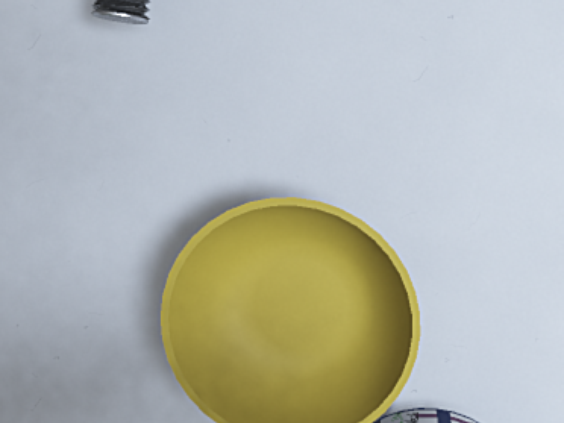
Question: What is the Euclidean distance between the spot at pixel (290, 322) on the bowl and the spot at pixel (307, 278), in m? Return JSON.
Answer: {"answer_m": 0.02}

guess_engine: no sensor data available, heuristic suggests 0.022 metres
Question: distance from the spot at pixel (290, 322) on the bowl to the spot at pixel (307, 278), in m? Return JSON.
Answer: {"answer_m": 0.02}

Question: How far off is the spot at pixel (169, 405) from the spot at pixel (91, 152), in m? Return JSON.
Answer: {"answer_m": 0.114}

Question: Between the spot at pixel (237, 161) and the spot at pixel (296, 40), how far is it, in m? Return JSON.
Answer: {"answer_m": 0.054}

